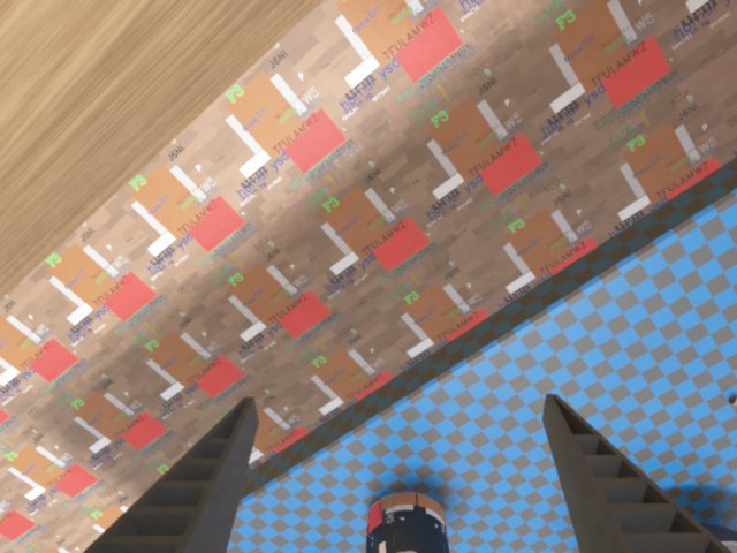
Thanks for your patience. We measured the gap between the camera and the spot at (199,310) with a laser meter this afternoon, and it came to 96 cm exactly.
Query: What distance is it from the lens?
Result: The stated value is 96 cm.
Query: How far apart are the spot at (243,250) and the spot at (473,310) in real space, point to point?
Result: 42.6 cm
